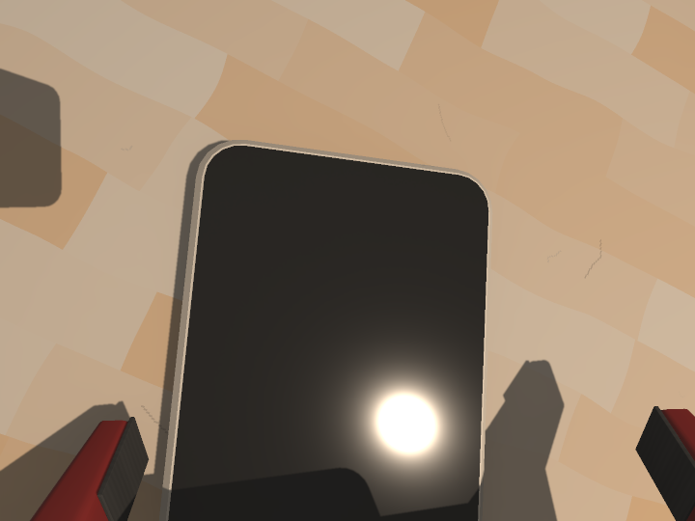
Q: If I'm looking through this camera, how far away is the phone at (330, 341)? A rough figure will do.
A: 12 cm.
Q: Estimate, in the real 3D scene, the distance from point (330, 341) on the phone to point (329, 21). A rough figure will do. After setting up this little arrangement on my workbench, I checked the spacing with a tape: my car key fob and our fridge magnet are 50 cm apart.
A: 8 cm.
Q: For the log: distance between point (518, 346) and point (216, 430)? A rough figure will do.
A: 8 cm.
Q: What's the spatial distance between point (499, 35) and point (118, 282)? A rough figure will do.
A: 12 cm.
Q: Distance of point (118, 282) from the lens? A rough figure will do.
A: 12 cm.
